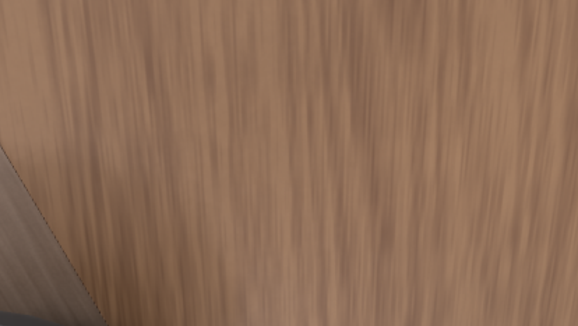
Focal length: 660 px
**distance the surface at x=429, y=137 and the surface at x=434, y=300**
approx. 2.1 in

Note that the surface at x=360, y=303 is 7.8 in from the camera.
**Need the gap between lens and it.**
7.8 in

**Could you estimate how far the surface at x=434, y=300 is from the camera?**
approx. 7.8 in

